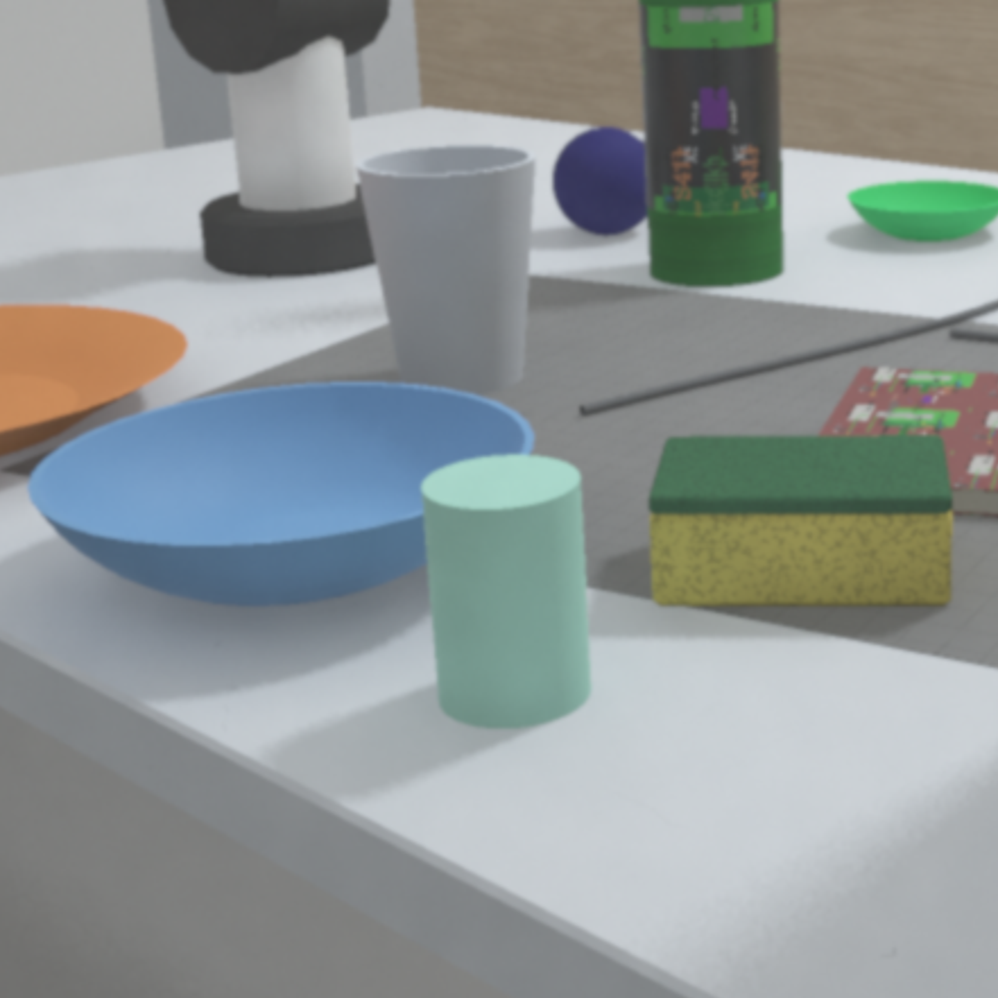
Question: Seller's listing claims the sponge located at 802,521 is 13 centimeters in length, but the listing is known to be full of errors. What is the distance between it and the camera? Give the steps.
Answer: Physical size: about 9.4 cm
Opposite edges: (650, 520), (951, 520)
Apparent size = 951 - 650 = 301 px
Focal length: about 1810 px
Distance from the camera = focal length * physical size / apparent size = 1810 * 9.4 / 301 = 56.5 cm
